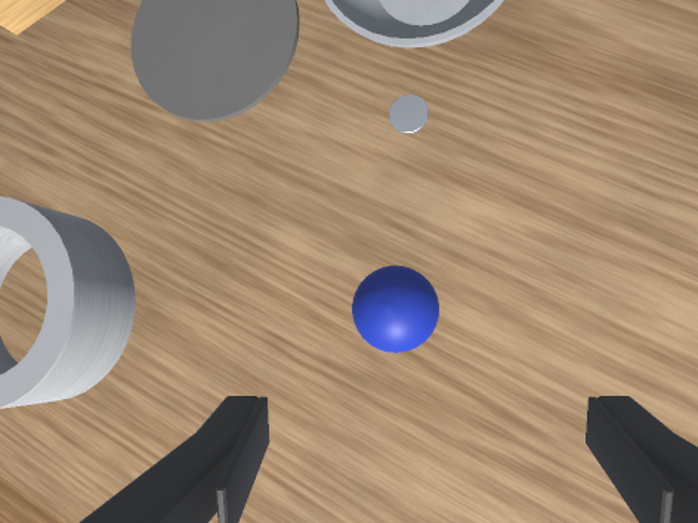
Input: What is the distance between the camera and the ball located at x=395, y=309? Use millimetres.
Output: 256 millimetres
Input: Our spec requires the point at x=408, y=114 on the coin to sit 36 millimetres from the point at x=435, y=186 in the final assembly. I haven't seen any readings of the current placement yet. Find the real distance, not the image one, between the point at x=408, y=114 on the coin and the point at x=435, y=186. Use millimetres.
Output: 39 millimetres
